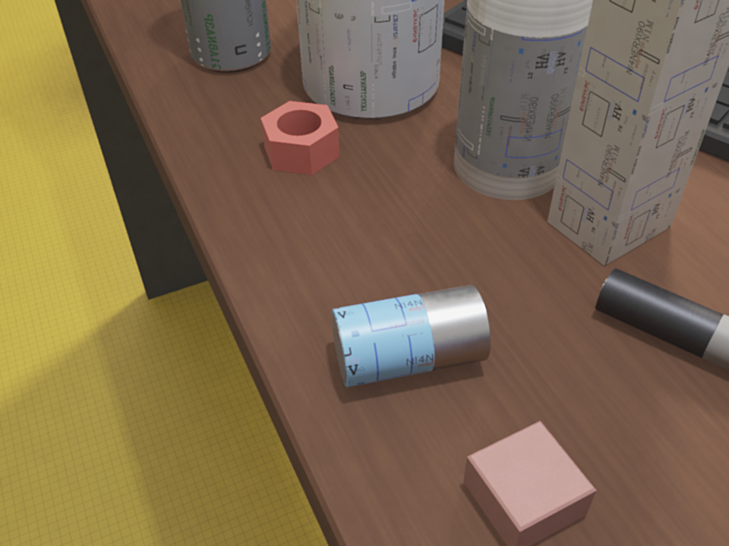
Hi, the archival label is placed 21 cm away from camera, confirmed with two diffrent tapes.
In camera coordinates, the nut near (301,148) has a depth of 42.4 cm.
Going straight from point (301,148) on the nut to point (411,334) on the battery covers 15 cm.
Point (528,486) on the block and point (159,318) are 101 cm apart.
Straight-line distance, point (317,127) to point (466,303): 17.1 cm.
